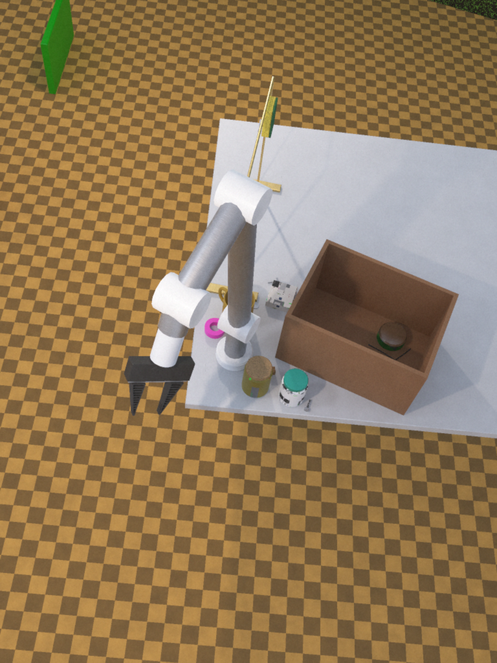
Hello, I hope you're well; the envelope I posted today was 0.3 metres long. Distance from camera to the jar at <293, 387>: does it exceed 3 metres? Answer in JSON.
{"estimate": false}
